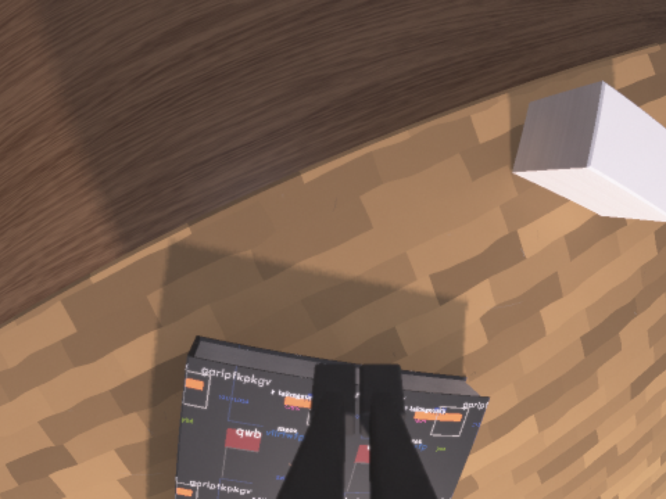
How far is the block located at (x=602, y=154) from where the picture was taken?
5.7 inches
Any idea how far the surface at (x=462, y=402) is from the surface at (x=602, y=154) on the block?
5 inches
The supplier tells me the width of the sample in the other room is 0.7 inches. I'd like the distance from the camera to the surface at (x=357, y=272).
7.7 inches
